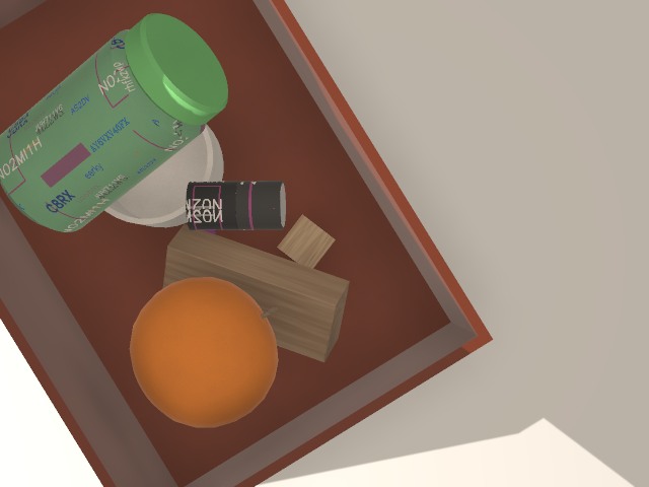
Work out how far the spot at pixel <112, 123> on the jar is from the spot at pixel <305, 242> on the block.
Approximately 7.4 in.

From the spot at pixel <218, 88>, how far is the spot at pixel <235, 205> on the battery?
Approximately 2.8 in.

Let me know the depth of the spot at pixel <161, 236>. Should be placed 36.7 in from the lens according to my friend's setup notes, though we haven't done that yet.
Approximately 37.1 in.

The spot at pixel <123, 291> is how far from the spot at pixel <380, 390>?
Approximately 8.2 in.

